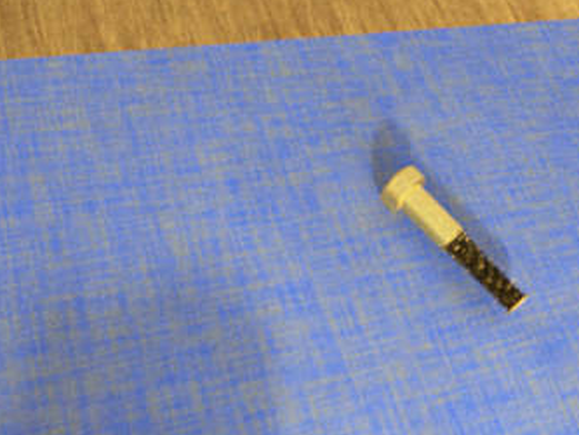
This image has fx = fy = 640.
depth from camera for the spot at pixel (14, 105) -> Looks like 33.6 centimeters.
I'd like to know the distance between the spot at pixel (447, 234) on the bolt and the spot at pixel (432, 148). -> The distance is about 6.9 centimeters.
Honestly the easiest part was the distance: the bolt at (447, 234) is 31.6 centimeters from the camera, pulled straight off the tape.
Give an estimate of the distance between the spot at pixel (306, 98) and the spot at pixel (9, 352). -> Straight line: 20 centimeters.
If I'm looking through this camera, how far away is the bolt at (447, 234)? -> That's 31.6 centimeters.
